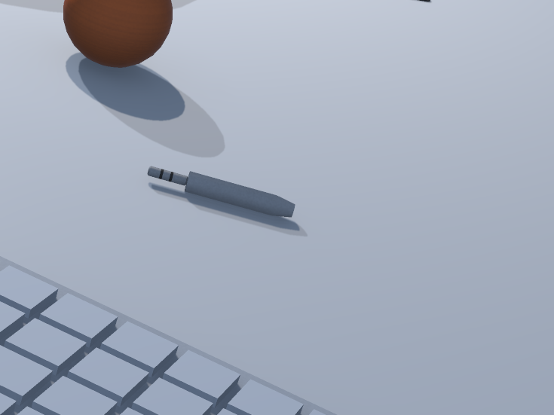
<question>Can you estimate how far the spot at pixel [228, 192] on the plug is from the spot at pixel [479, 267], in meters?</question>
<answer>Around 0.094 m.</answer>
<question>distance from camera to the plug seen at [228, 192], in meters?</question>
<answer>Around 0.582 m.</answer>
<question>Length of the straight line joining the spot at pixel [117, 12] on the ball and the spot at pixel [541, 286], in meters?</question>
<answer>Around 0.189 m.</answer>
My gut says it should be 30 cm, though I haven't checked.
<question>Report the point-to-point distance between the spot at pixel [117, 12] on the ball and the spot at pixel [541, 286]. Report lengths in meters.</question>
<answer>Around 0.189 m.</answer>
